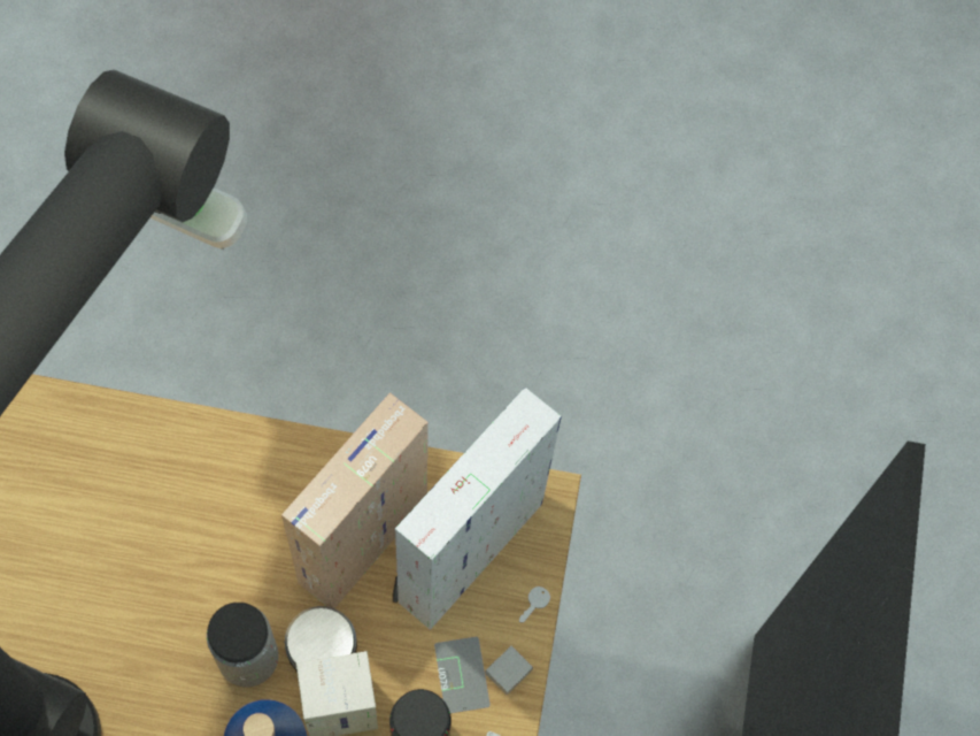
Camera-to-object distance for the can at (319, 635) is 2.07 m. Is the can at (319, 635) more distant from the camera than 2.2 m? No.
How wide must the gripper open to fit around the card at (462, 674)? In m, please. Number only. 0.05
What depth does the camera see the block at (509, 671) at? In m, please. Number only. 2.07
